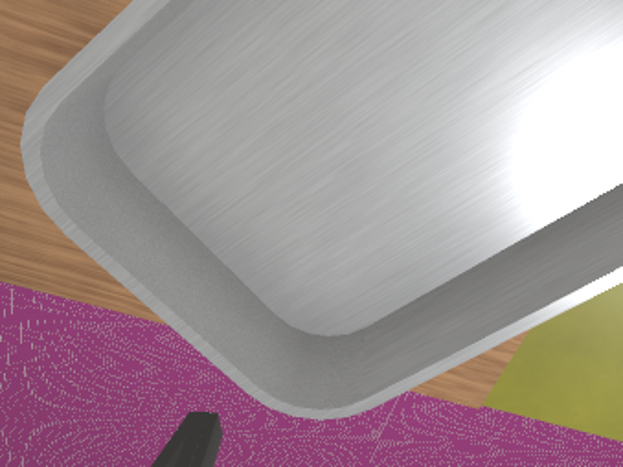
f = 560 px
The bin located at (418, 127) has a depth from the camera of 26.5 centimetres.
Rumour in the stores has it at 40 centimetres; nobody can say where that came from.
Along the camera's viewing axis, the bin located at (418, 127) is 26.5 centimetres out.
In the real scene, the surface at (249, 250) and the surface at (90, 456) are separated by 138.5 centimetres, point to point.
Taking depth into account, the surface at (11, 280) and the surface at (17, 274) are 0.6 centimetres apart.
